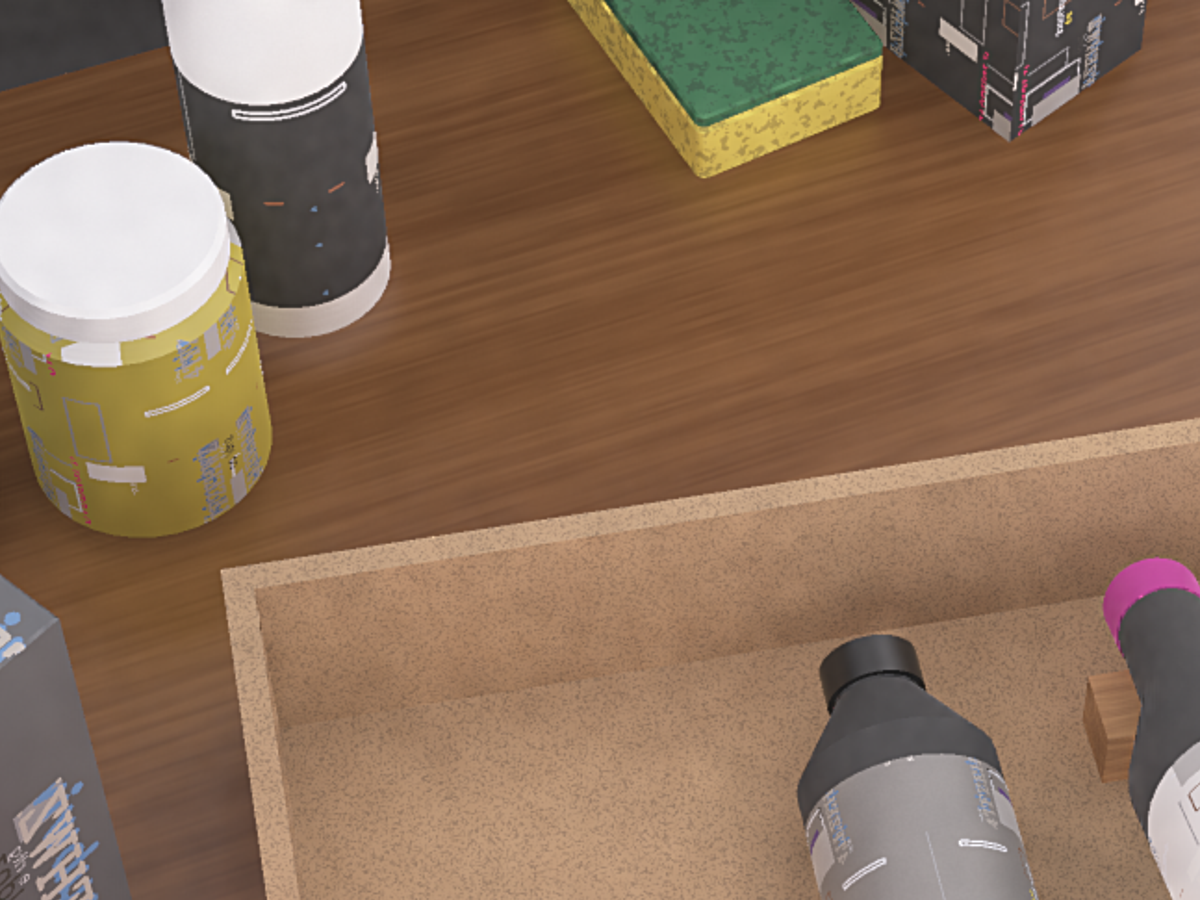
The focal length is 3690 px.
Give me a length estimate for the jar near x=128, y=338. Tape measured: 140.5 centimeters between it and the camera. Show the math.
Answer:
Depth = 140.5 cm, as given
Edge pixels: (94, 146), (159, 536)
Apparent size = sqrt((159 - 94)^2 + (536 - 146)^2) = 395 px
Actual size = depth * apparent size / focal length = 140.5 * 395 / 3690 = 15.0 cm
